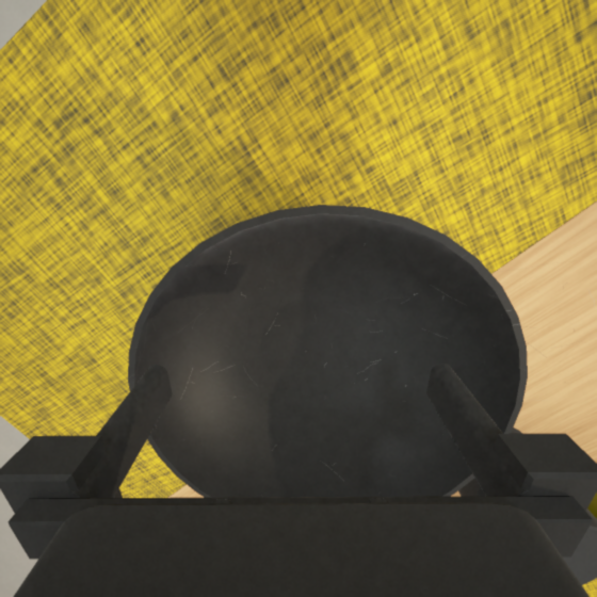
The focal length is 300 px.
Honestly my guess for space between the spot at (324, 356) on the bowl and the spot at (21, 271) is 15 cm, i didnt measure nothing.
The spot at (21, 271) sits 17.4 cm from the camera.
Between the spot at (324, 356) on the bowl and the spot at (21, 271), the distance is 18.6 cm.
